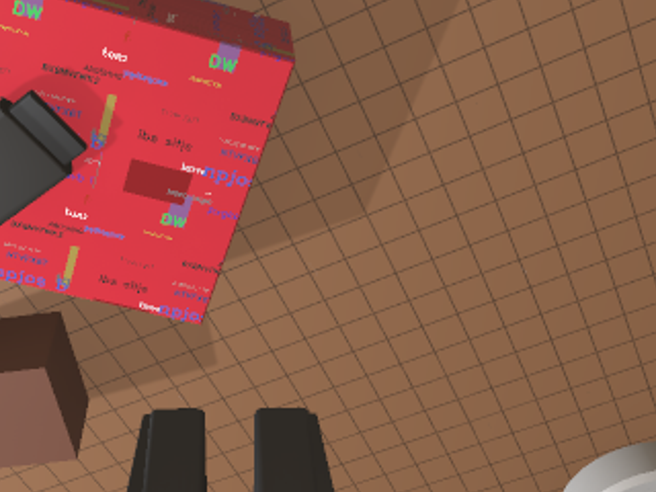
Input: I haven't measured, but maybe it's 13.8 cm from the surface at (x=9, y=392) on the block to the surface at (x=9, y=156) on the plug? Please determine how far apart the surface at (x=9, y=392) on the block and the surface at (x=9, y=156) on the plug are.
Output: 12.3 cm
